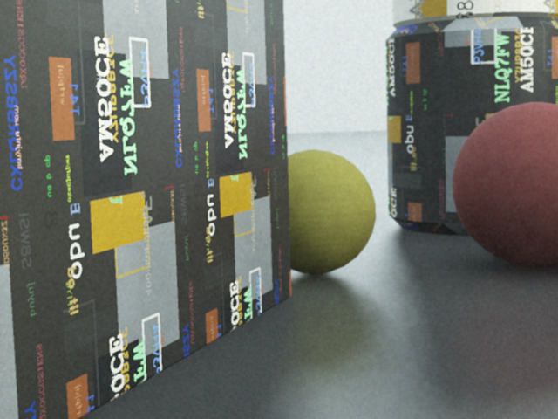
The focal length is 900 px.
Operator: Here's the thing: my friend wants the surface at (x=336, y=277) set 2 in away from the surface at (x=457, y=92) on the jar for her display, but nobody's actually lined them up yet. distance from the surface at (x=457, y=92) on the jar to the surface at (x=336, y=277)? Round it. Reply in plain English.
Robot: Roughly 5 in.
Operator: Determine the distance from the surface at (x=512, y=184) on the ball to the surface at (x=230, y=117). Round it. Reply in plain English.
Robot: Estimated: 4 in.
